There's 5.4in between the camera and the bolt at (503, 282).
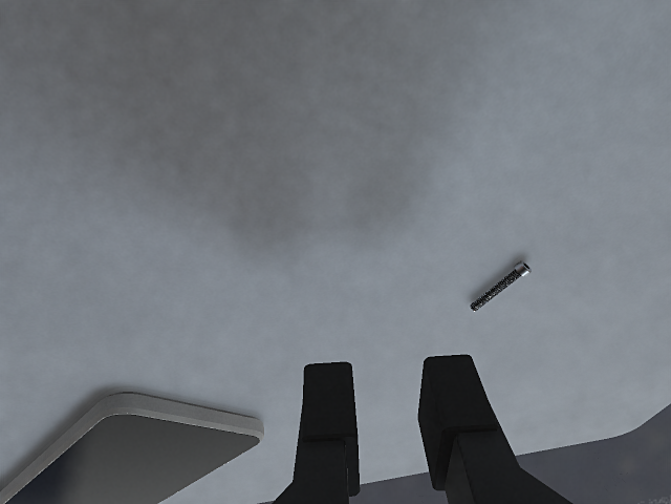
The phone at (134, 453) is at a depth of 6.9in.
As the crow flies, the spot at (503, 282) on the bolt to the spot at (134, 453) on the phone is 6.5in.
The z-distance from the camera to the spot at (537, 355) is 7.4in.
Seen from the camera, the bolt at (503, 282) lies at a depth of 5.4in.
